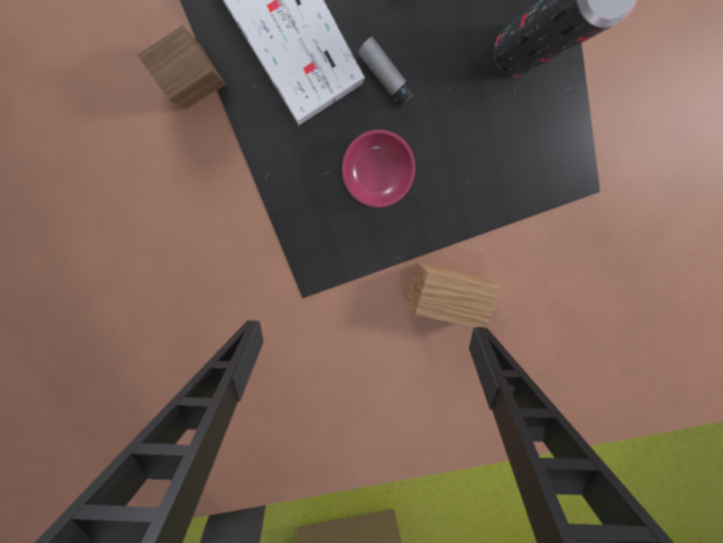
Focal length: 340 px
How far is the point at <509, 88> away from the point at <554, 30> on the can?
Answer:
103mm
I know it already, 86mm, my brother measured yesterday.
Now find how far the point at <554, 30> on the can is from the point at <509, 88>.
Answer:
86mm
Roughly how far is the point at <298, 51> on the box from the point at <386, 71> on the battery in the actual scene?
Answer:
76mm
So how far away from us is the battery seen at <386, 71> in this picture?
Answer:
296mm
